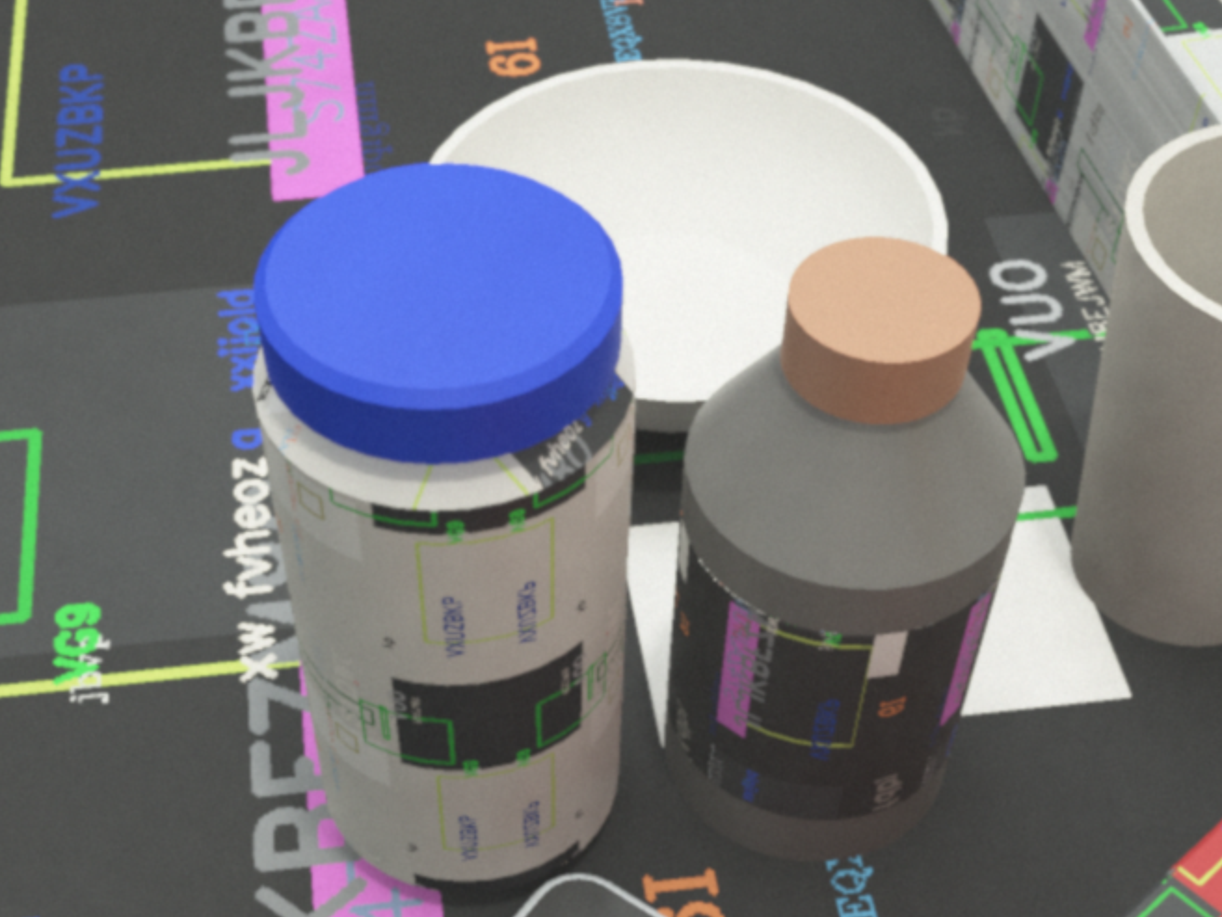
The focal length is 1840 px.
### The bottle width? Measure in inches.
~2.2 inches.

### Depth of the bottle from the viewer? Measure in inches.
~11.8 inches.

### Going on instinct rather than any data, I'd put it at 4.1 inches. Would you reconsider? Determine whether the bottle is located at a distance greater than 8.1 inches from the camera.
Yep.

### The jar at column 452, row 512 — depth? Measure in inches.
~10.7 inches.

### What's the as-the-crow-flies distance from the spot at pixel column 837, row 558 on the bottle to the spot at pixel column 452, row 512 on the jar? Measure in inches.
~2.7 inches.

